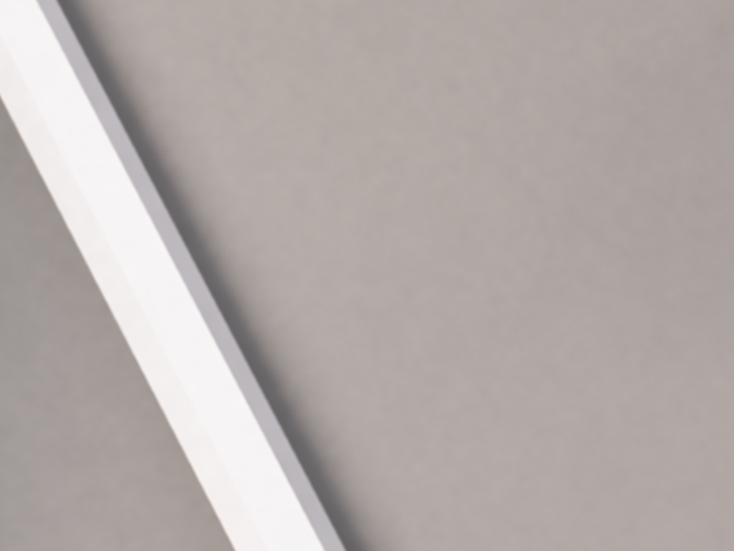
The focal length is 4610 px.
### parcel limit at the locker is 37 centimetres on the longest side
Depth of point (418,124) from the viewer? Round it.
50 centimetres.

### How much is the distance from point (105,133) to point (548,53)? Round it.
5 centimetres.

